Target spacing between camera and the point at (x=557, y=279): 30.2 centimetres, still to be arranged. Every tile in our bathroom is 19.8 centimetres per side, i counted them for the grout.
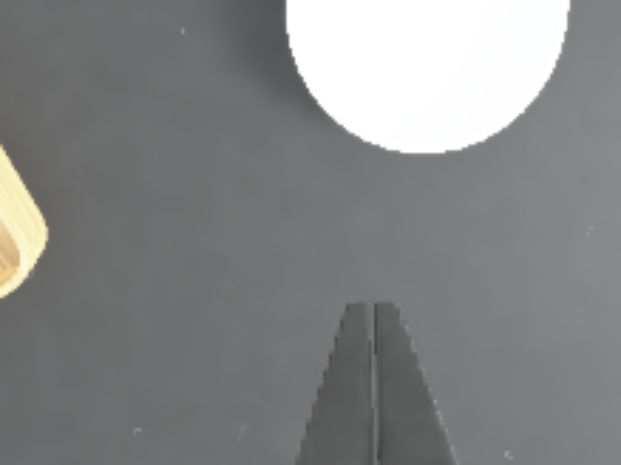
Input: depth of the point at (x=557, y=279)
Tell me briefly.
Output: Roughly 37.4 centimetres from the viewpoint.
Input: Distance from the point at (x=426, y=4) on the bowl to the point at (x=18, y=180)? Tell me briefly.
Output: About 20 centimetres apart.
